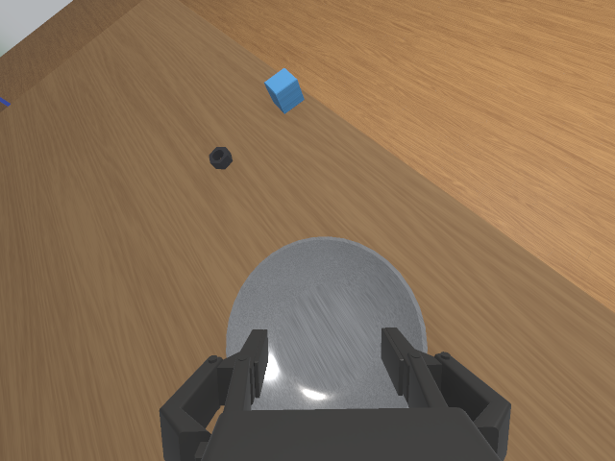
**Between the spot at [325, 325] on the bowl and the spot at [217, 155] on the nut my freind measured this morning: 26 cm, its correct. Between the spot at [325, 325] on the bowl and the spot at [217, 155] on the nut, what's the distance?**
26 cm

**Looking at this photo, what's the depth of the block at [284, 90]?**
33.7 cm

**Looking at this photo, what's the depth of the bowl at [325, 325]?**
24.2 cm

